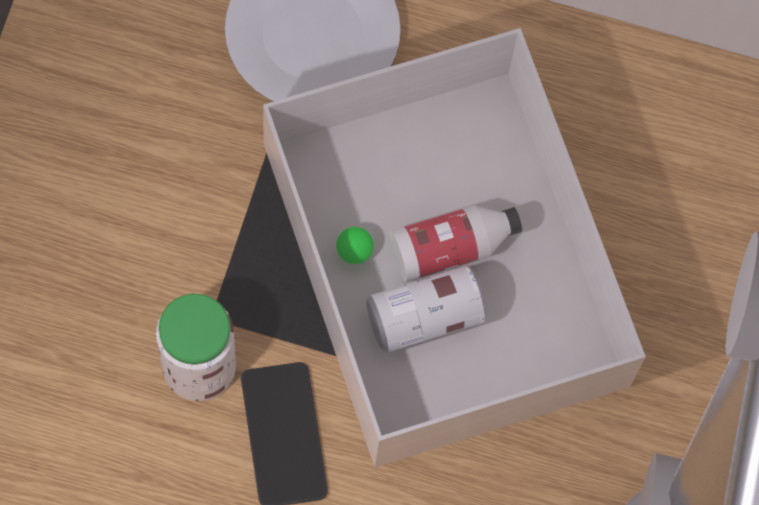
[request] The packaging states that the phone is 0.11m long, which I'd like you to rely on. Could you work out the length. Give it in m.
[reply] 0.11m
